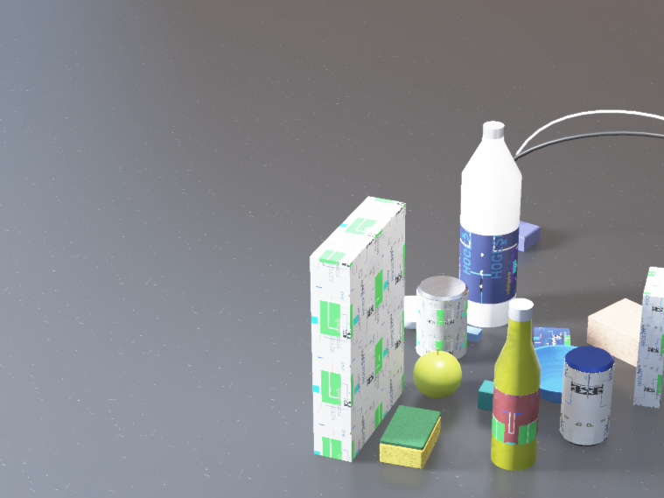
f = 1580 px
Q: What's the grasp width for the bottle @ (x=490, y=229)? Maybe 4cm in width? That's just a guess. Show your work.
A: Distance ≈ 234.2 cm
Endpoints: (460, 223), (519, 225)
Apparent size = √((519 − 460)² + (225 − 223)²) = 59 px
Real size = distance × apparent size ÷ focal length = 234.2 × 59 ÷ 1580 = 8.7 cm
